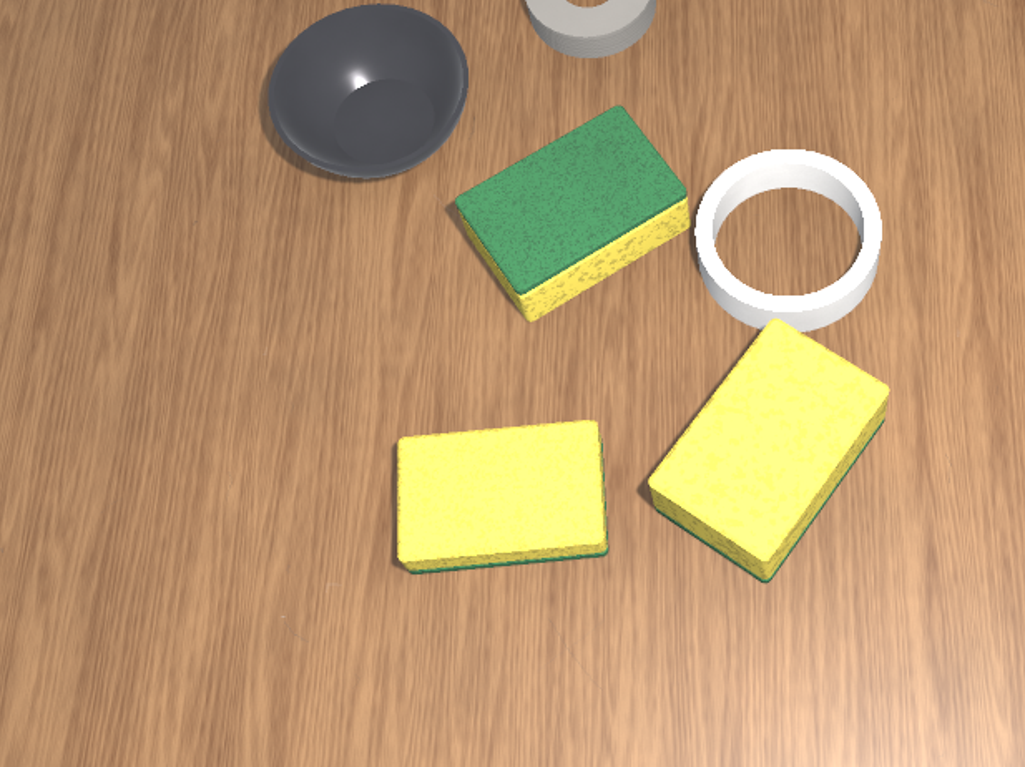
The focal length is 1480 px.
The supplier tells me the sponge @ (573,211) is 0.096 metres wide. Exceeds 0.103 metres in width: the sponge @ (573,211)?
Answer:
Nope.
